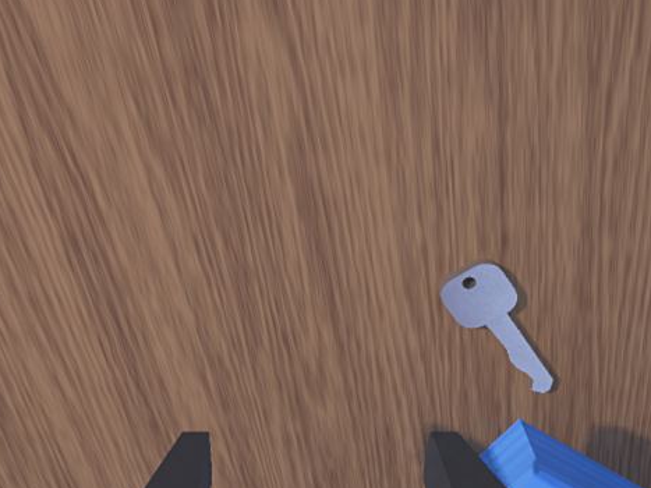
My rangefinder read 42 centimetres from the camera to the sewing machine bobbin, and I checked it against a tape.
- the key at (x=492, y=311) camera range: 17.9 centimetres
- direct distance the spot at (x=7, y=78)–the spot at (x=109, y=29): 3.1 centimetres
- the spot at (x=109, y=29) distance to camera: 14.5 centimetres
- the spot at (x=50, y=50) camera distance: 14.7 centimetres
